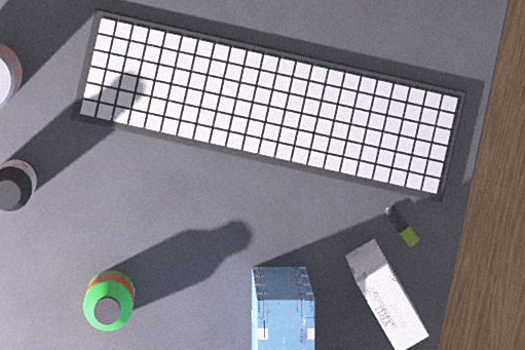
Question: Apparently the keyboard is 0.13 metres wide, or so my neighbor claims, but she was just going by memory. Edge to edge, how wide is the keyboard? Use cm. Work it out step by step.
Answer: Depth ≈ 254.4 cm
Edge pixels: (256, 160), (281, 50)
Span in pixels = sqrt((281 - 256)^2 + (160 - 50)^2) = 113 px
Focal length ≈ 2240 px
Actual span = depth * span in pixels / focal length = 254.4 * 113 / 2240 = 12.8 cm
